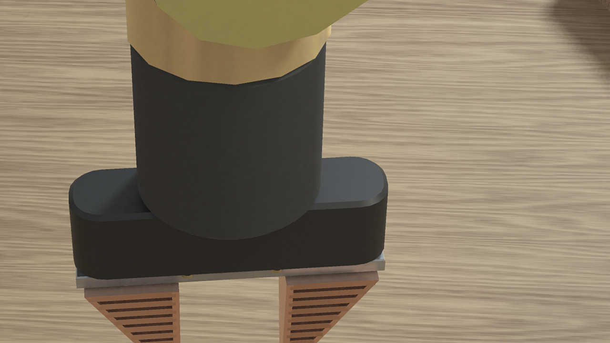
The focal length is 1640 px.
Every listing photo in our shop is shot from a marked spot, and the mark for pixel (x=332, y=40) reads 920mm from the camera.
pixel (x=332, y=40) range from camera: 920mm
